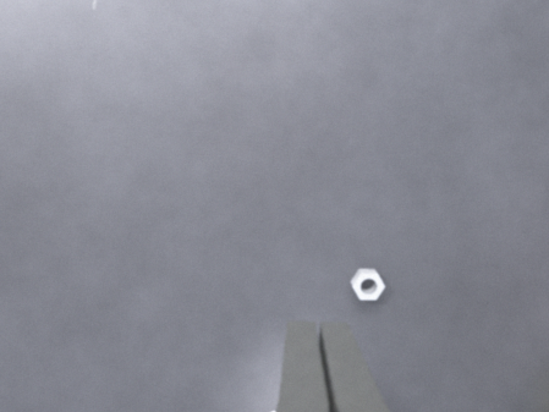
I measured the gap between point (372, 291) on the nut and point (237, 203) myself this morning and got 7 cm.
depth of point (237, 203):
19 cm.
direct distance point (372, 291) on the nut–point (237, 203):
7 cm.
